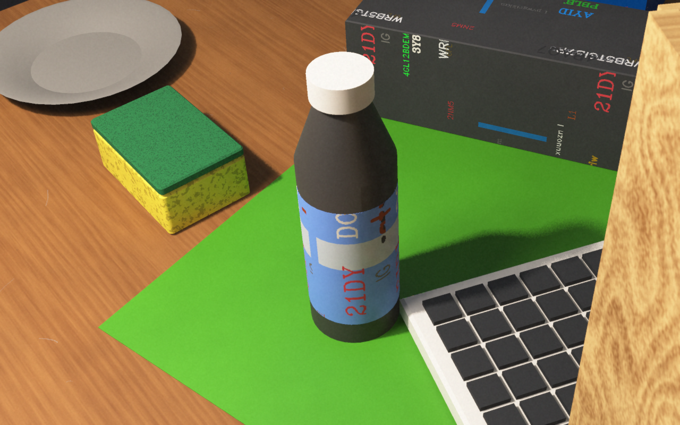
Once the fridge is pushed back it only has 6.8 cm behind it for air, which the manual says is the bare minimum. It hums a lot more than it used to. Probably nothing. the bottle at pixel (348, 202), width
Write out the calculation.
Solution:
Distance from the camera: about 43.8 cm
Opposite edges: (298, 198), (397, 196)
Span in the image = sqrt((397 - 298)^2 + (198 - 196)^2) = 99 px
Focal length: about 920 px
True span = distance from the camera * span in the image / focal length = 43.8 * 99 / 920 = 4.7 cm
